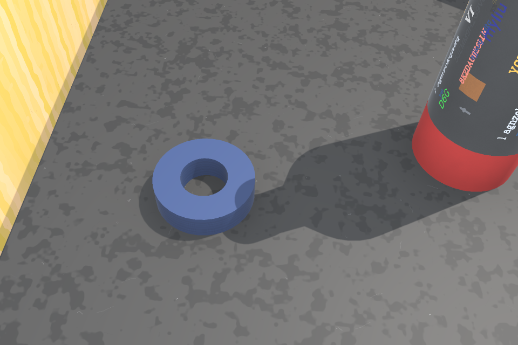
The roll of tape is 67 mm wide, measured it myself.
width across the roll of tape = 67 mm
